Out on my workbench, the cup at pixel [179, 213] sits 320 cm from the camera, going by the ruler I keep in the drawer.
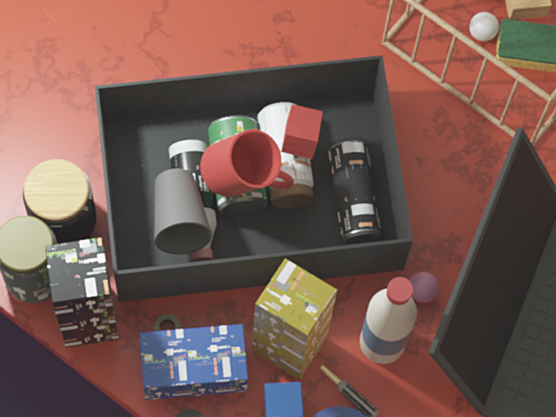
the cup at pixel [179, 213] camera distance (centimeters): 320
